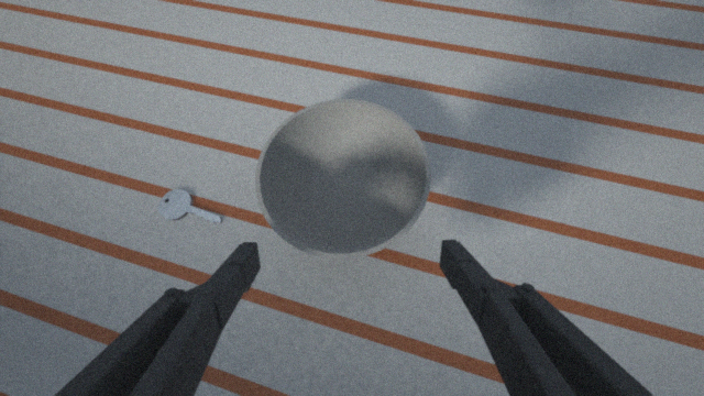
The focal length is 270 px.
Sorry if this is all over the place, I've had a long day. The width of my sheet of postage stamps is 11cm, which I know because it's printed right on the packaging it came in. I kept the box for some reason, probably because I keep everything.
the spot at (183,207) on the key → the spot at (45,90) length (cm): 21.4
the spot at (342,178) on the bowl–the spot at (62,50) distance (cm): 34.3
